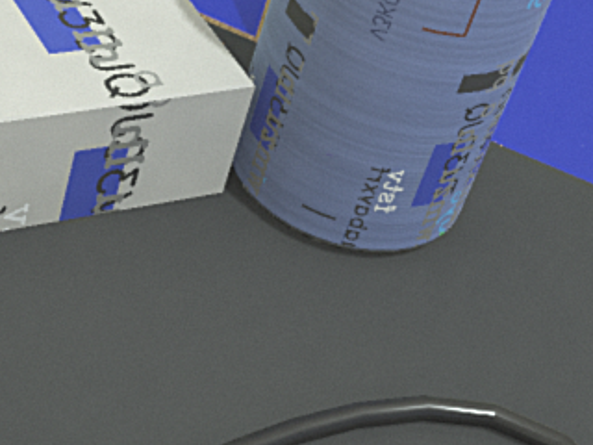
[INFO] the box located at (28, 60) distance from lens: 0.472 m.
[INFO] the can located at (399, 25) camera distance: 0.458 m.
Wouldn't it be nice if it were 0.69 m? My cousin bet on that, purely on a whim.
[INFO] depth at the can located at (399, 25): 0.458 m.
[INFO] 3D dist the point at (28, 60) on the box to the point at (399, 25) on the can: 0.101 m.
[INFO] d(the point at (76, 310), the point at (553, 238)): 0.16 m.
